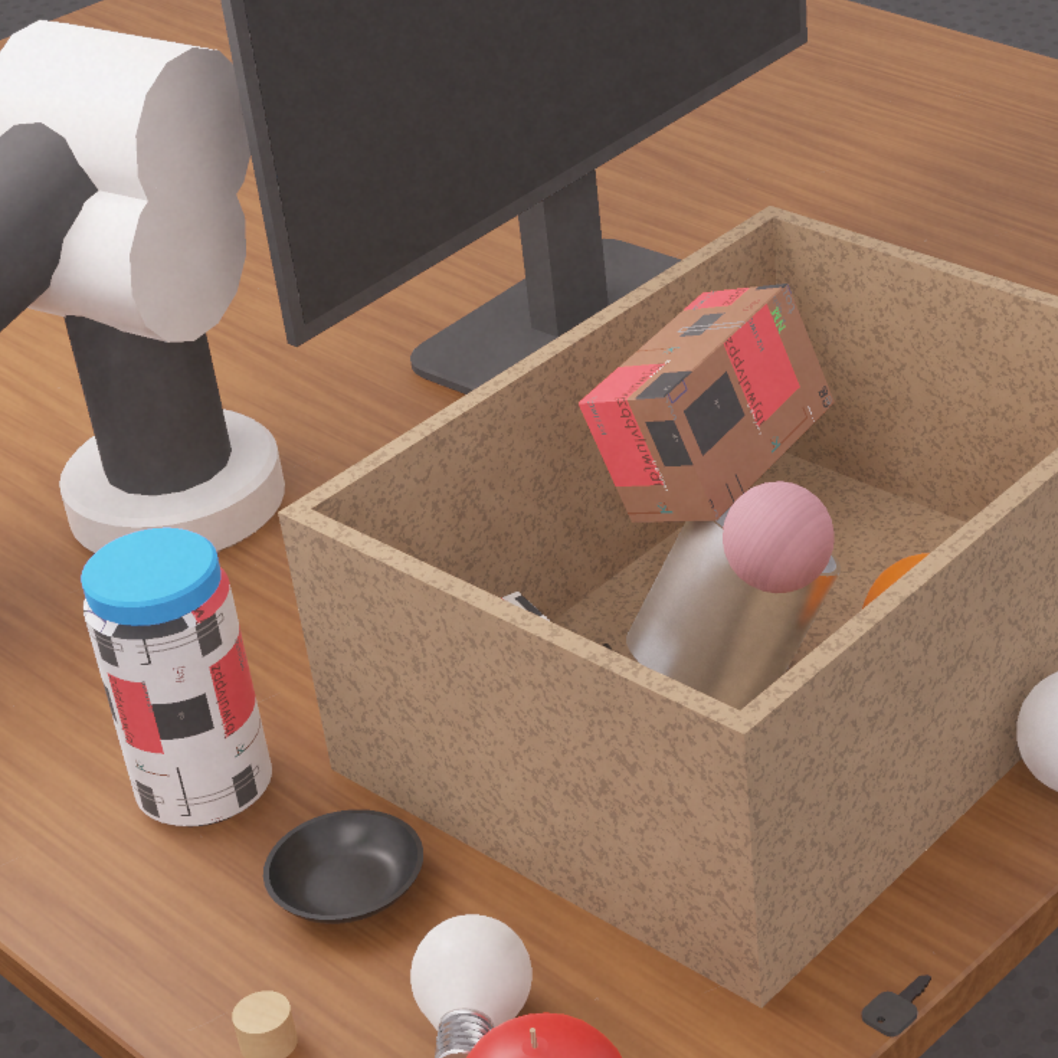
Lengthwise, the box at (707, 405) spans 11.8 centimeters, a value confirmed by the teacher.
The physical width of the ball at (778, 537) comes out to 4.8 centimeters.
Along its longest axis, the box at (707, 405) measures 11.8 centimeters.
